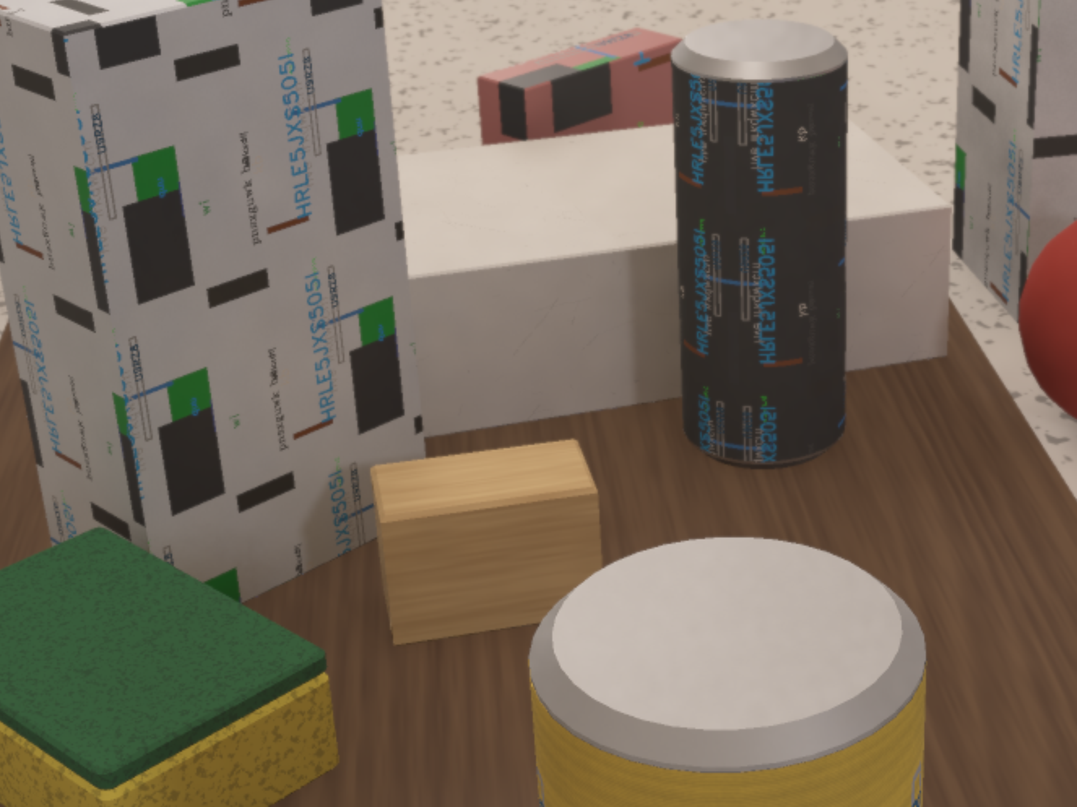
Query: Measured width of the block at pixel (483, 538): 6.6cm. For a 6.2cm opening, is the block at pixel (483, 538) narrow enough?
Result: no
